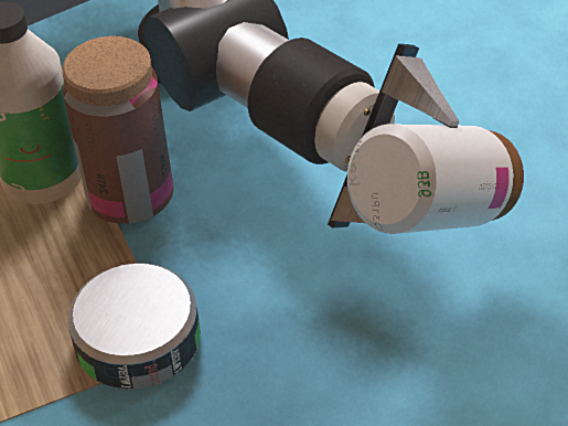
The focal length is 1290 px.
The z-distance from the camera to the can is 0.834 m.
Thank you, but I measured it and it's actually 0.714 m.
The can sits 0.714 m from the camera.
